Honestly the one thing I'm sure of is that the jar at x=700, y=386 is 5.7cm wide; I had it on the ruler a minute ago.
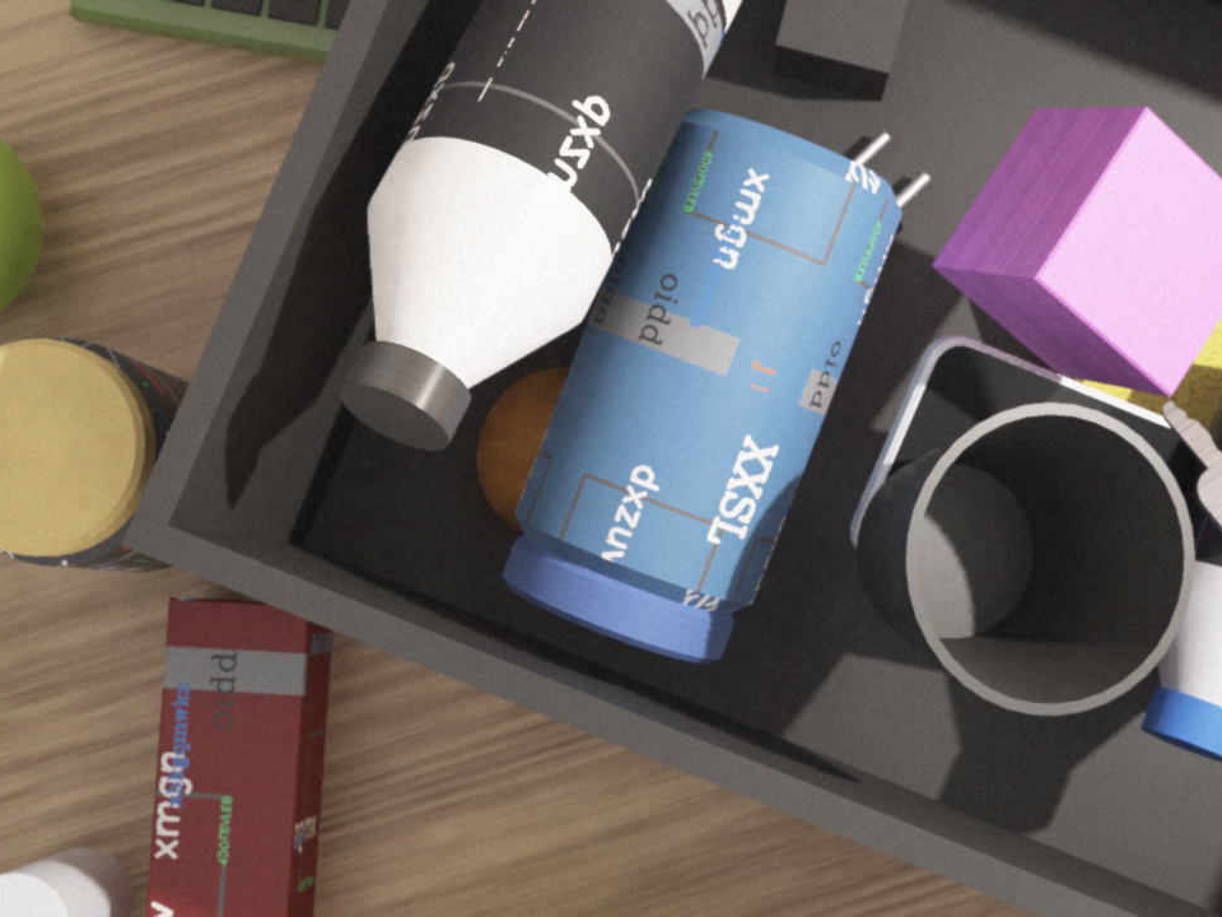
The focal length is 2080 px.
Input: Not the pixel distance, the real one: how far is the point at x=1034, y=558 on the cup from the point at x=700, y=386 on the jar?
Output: Straight line: 9.9cm.
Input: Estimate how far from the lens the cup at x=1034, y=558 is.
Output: 49.9cm.
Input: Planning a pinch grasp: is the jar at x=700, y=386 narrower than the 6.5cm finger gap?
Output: yes
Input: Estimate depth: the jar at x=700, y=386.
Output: 45.5cm from the camera.
